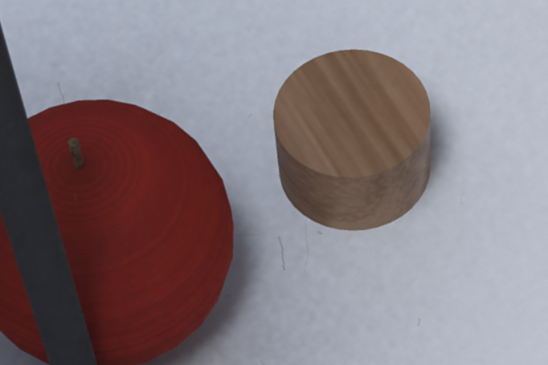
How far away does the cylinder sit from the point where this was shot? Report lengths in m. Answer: 0.537
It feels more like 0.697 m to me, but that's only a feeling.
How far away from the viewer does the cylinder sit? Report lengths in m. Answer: 0.537
